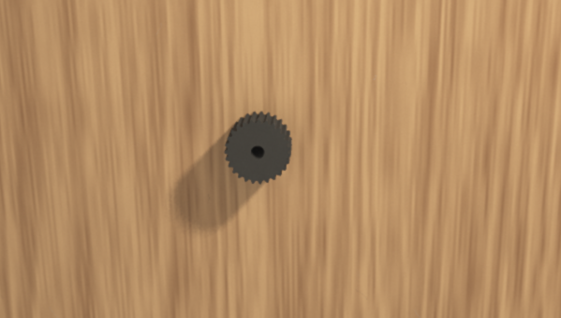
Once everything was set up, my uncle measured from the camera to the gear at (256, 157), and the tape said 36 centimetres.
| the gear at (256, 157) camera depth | 36 centimetres. |
